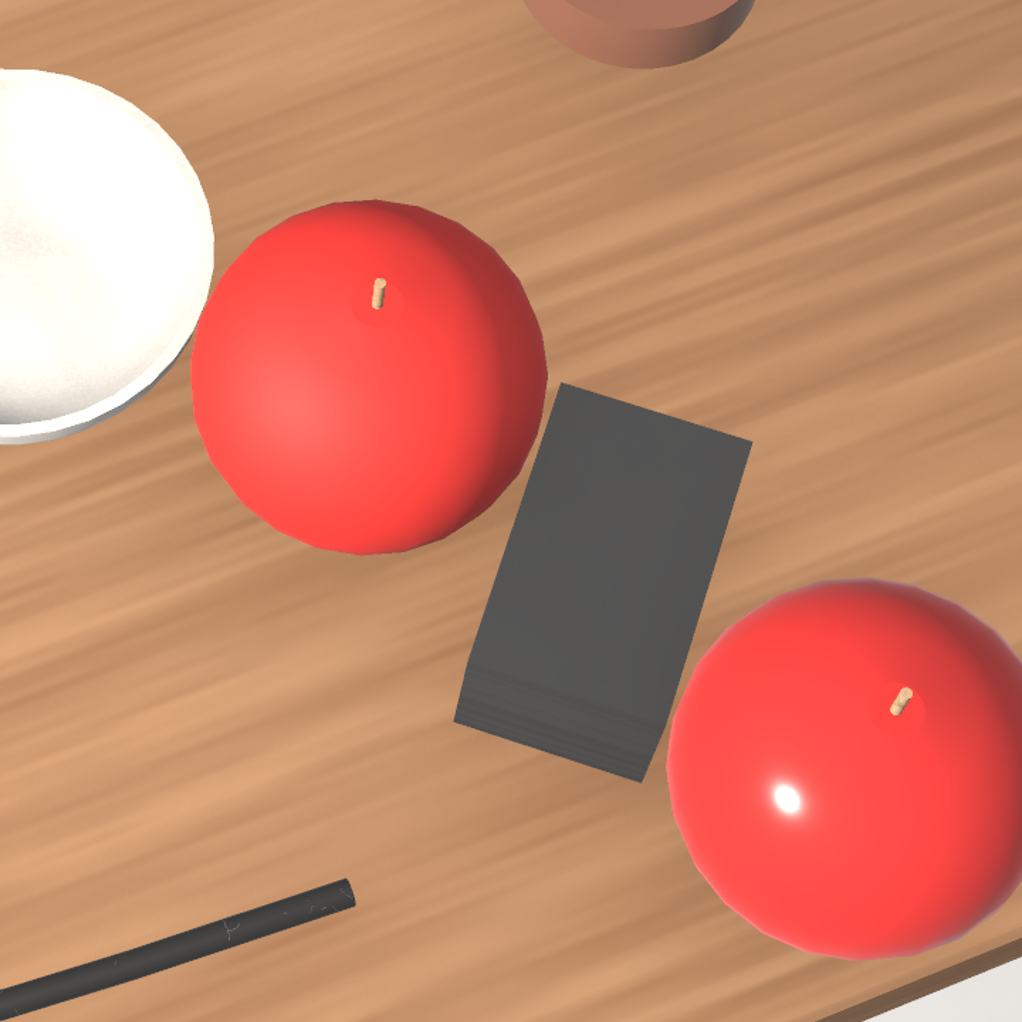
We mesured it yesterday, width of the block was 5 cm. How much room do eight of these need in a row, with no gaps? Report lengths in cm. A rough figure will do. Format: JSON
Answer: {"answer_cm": 40}
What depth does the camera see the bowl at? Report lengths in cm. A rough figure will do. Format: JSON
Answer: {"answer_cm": 90}
